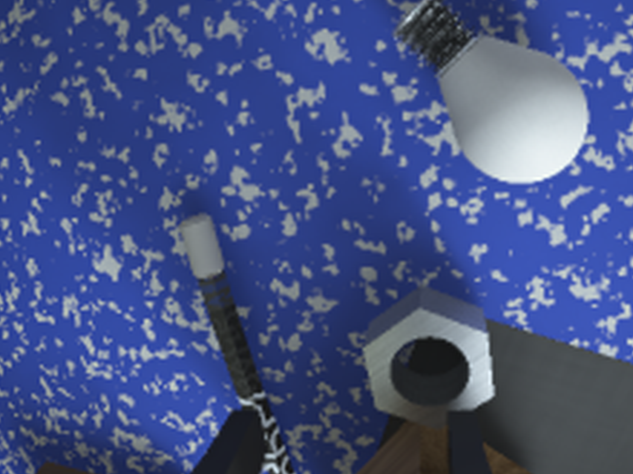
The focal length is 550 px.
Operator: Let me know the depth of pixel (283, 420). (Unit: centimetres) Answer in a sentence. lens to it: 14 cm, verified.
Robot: You said it's 14 cm.
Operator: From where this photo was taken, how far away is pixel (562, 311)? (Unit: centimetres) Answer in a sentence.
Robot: The depth is 11.7 cm.
